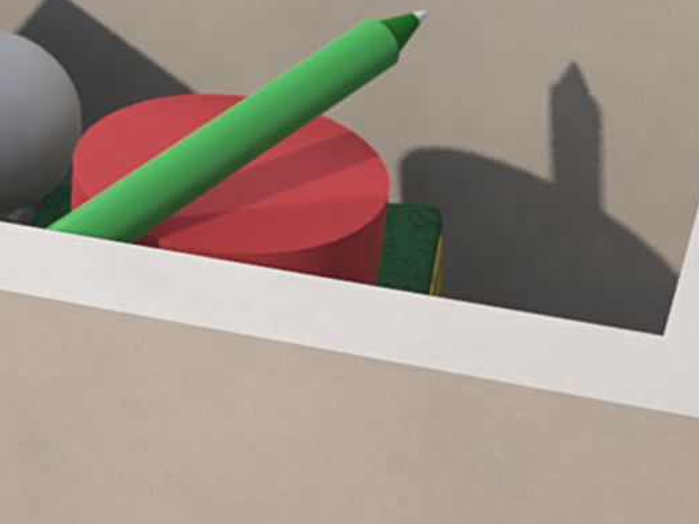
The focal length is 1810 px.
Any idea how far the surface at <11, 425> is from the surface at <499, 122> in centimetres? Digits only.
20.9
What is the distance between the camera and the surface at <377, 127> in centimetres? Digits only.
43.3
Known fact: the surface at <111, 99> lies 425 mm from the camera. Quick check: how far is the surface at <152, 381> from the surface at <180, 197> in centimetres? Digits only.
10
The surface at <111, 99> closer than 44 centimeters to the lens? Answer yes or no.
yes
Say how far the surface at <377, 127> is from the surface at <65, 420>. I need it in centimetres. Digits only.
20
